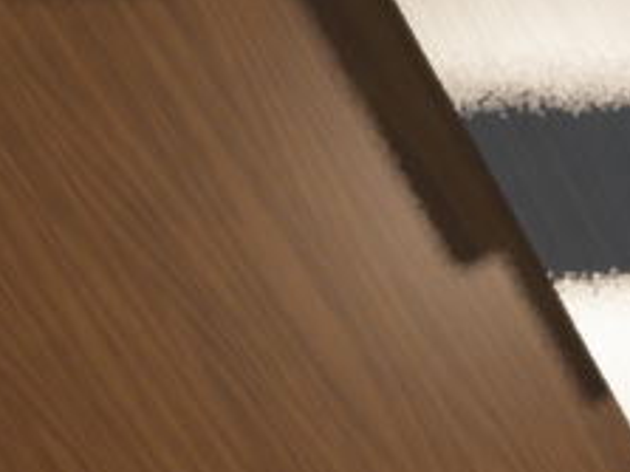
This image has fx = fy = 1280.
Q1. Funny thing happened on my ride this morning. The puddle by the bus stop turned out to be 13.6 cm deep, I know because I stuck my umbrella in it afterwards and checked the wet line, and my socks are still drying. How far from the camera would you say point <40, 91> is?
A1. about 115.2 cm

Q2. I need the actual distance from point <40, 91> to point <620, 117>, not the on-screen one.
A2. about 87.7 cm

